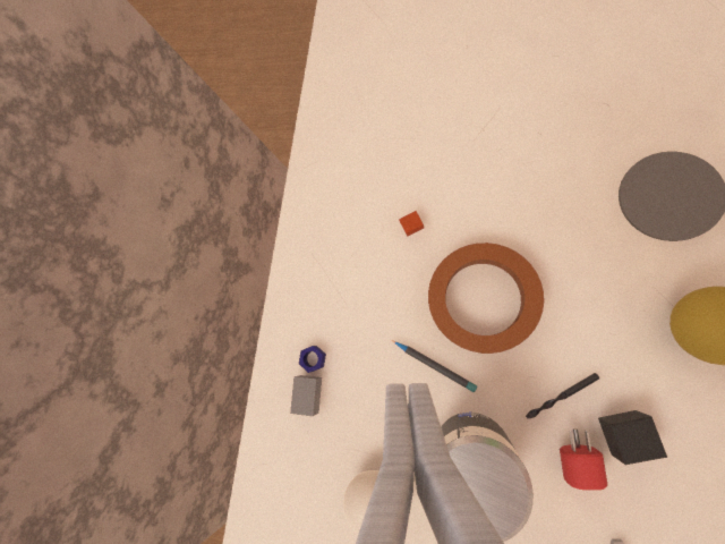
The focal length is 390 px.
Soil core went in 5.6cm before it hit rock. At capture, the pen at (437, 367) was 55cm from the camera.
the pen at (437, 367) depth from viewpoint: 55cm
